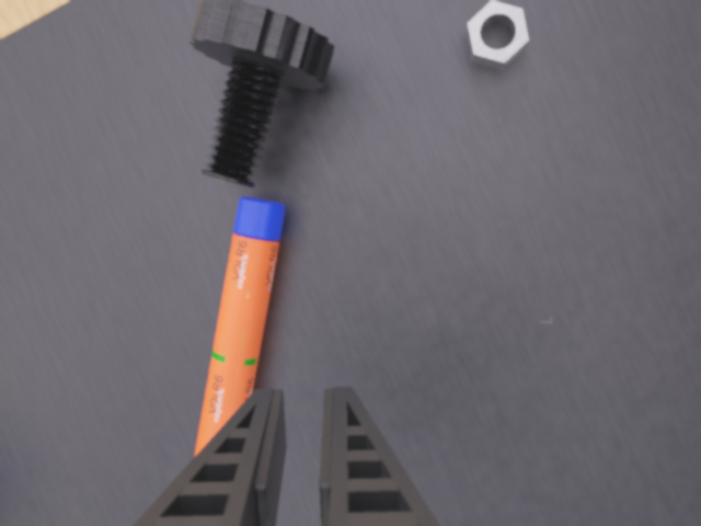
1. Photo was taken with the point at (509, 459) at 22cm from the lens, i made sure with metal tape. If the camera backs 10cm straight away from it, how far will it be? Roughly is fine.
32cm.
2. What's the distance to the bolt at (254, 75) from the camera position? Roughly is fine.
Roughly 19cm.
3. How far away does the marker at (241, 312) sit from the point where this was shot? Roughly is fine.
Roughly 21cm.
